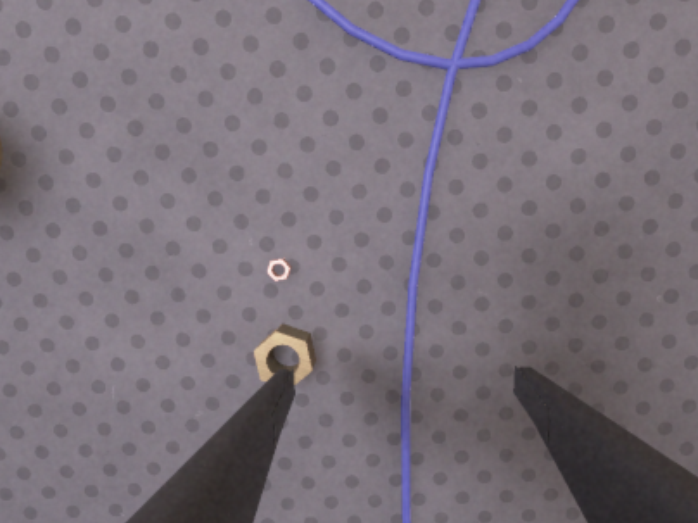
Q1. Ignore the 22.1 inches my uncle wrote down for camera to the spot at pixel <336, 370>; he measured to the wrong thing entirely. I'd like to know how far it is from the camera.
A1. Approximately 8.2 inches.

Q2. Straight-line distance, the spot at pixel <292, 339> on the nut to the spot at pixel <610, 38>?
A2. Approximately 8 inches.

